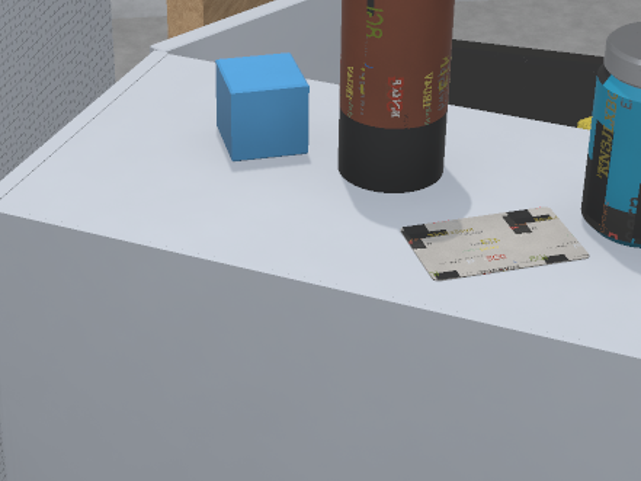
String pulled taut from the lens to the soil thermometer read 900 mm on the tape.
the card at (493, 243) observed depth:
810 mm
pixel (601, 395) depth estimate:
744 mm
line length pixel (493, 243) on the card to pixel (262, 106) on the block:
156 mm
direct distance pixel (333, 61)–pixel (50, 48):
582 mm
